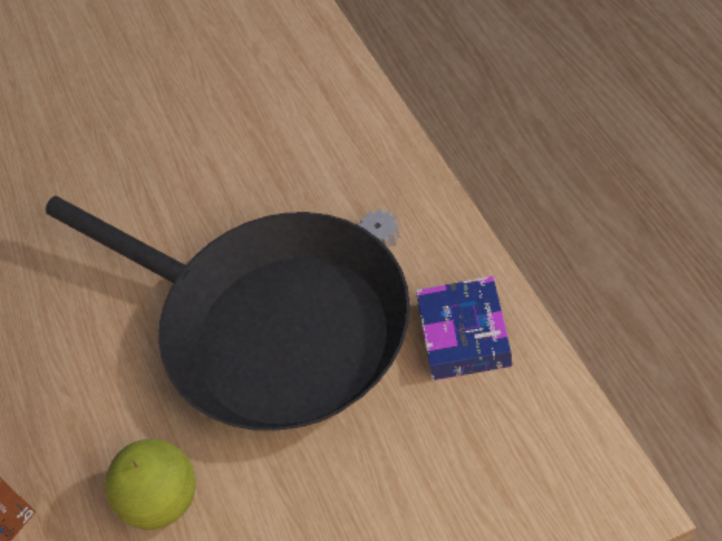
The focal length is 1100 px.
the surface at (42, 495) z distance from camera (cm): 100.6
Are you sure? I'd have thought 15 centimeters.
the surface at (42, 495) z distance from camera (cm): 100.6
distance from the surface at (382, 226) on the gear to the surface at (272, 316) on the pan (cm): 14
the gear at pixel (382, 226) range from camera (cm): 109.7
